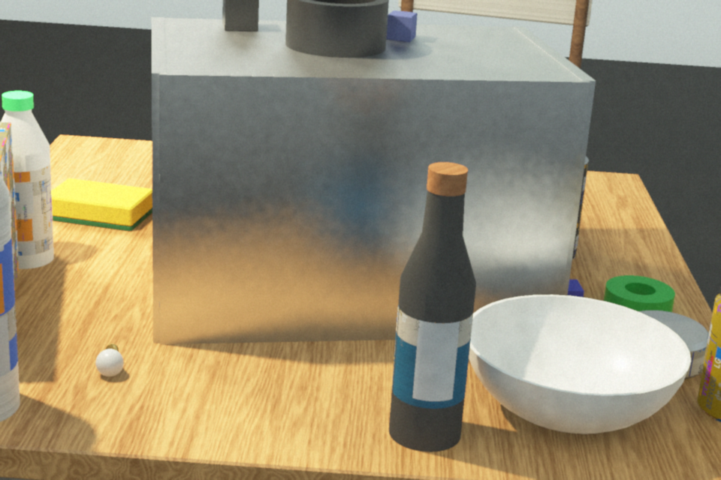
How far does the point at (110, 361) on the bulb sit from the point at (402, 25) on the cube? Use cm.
Measured in 3D, the distance from the point at (402, 25) on the cube to the point at (110, 361) on the bulb is 43.7cm.
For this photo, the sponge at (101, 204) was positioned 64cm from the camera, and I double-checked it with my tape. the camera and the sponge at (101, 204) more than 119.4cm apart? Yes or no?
No
